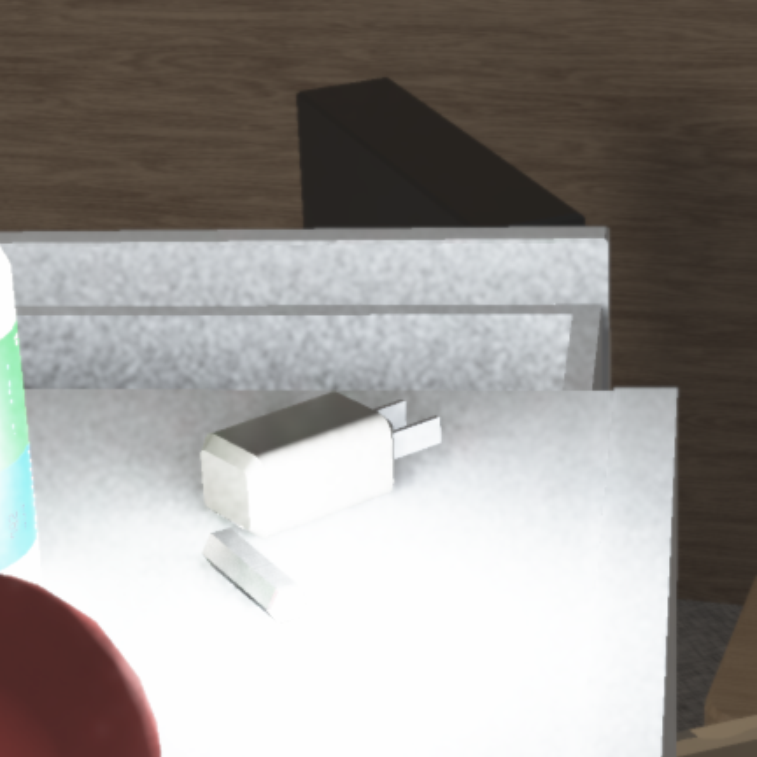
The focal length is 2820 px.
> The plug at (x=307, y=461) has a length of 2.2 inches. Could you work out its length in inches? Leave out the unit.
2.2
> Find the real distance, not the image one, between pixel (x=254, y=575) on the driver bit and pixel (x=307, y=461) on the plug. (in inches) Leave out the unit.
1.5
